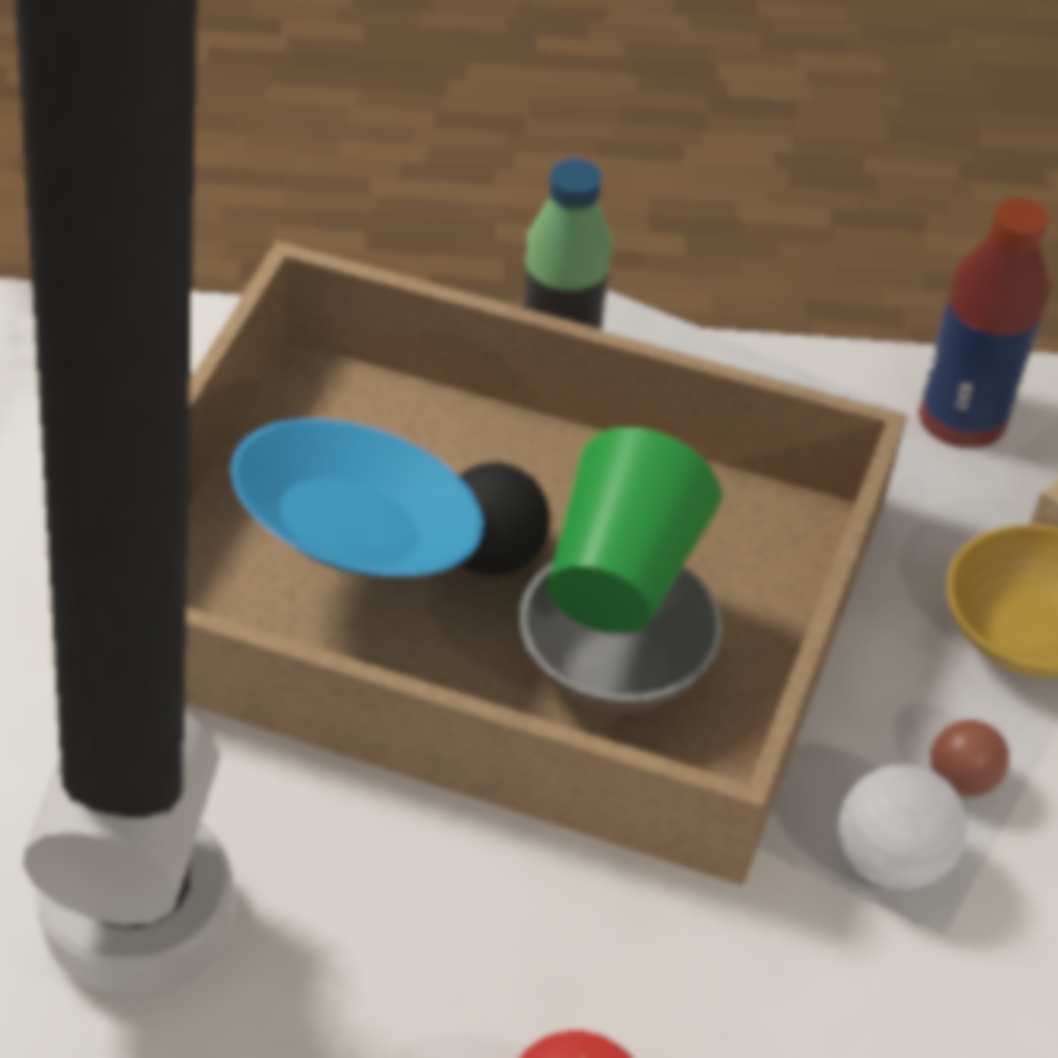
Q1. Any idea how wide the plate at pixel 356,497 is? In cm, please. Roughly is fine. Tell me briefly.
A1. About 14 centimetres.

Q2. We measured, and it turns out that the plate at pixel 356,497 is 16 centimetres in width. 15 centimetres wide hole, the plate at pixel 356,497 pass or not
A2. No

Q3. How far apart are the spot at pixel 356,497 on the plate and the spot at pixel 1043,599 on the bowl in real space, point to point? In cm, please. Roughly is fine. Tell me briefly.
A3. I get 46 centimetres.

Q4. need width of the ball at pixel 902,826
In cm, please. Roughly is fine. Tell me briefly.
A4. 7 centimetres

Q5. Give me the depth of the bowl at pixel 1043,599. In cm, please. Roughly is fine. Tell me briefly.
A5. It's 152 centimetres away.

